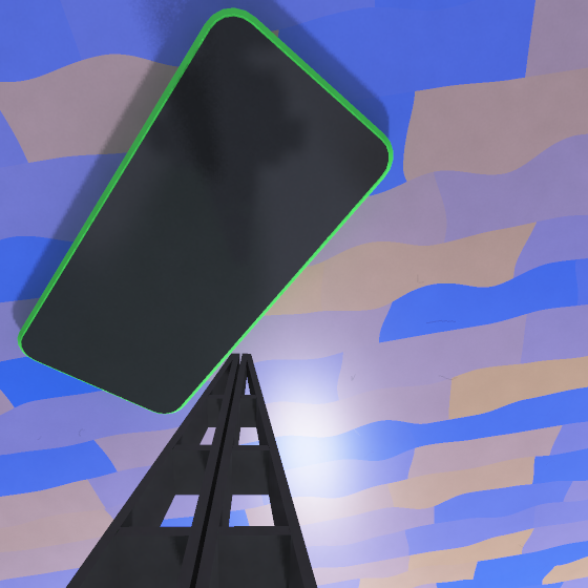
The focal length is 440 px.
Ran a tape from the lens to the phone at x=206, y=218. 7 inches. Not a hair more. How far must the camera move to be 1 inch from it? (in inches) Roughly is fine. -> 6 inches
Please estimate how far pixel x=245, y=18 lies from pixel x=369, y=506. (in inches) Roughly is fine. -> 12 inches
